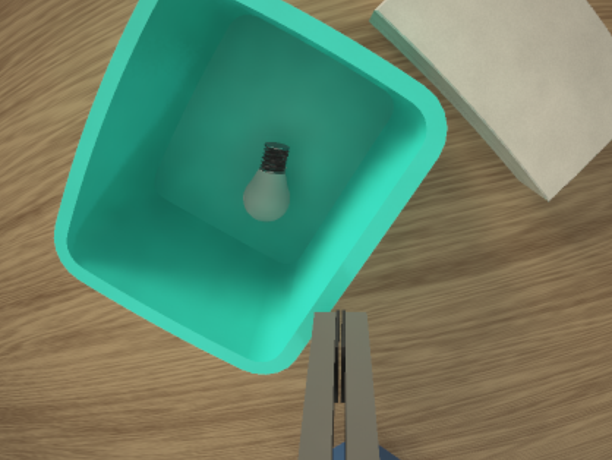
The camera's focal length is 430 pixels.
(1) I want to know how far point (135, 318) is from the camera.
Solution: Approximately 24.6 centimeters.
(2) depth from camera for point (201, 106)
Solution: Approximately 19.5 centimeters.
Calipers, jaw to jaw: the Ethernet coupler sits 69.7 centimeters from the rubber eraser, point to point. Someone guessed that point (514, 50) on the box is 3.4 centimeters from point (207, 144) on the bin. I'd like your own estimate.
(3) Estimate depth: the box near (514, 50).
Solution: Approximately 14.1 centimeters.
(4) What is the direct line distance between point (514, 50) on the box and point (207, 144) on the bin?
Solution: Approximately 14.3 centimeters.
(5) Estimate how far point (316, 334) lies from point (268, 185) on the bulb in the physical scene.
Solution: Approximately 8.5 centimeters.
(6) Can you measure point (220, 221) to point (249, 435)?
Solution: Approximately 16 centimeters.
